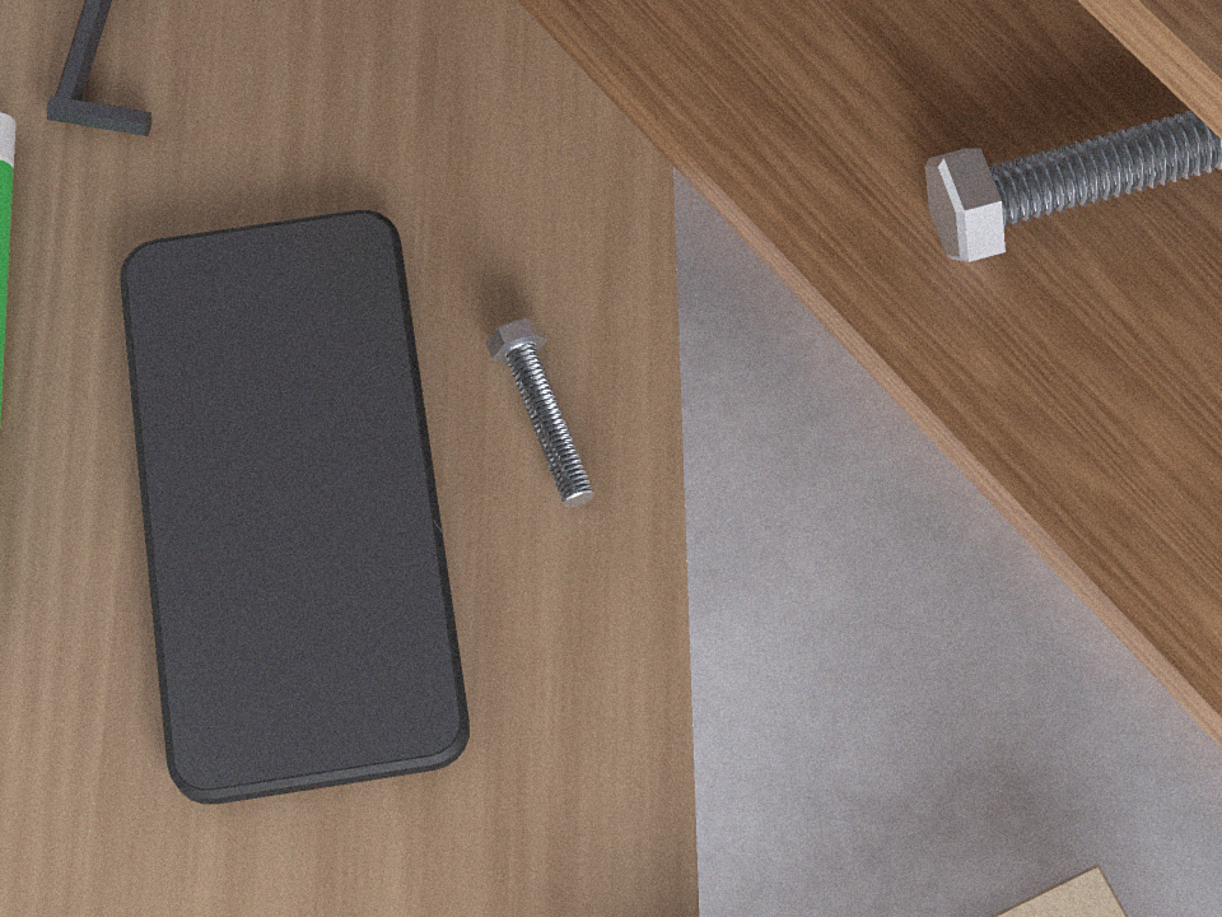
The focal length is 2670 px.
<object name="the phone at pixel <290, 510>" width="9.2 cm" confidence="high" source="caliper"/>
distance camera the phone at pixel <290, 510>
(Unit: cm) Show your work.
Real size: about 9.2 cm (from the question)
Endpoints: (144, 527), (435, 485)
Size in the image = sqrt((435 - 144)^2 + (527 - 485)^2) = 294 px
Depth = focal length * real size / size in the image = 2670 * 9.2 / 294 = 83.6 cm
